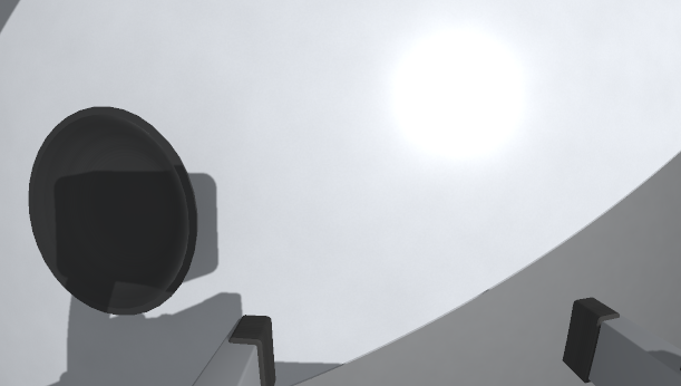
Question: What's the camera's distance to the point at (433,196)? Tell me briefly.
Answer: Roughly 154 mm.

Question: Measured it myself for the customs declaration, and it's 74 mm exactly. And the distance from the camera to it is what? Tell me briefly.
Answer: Using the given value, 74 mm.

